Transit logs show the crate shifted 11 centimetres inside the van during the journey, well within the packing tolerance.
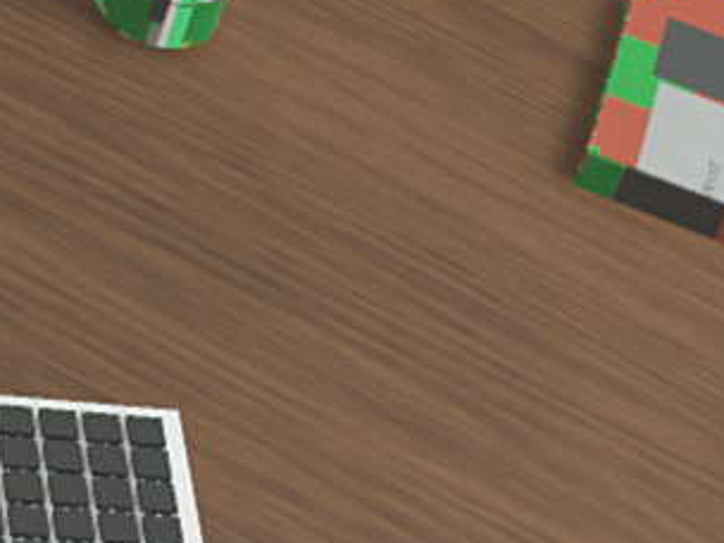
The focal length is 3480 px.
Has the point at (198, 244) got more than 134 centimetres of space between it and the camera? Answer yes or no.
yes
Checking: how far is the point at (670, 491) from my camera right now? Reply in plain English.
Seen from the camera, the point at (670, 491) lies at a depth of 157 centimetres.
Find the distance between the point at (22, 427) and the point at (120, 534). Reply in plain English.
The direct distance between the point at (22, 427) and the point at (120, 534) works out to 7 centimetres.
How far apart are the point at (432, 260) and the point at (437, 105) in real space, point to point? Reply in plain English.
The vector from the point at (432, 260) to the point at (437, 105) has a length of 12 centimetres.
